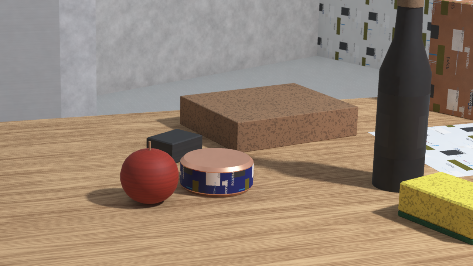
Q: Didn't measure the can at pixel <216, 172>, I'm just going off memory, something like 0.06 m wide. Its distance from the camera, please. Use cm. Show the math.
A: Actual size ≈ 8.3 cm
Edge pixels: (180, 172), (253, 172)
Size in the image = 253 − 180 = 73 px
Focal length ≈ 1030 px
Distance from the camera = focal length × actual size / size in the image = 1030 × 8.3 / 73 = 117.1 cm
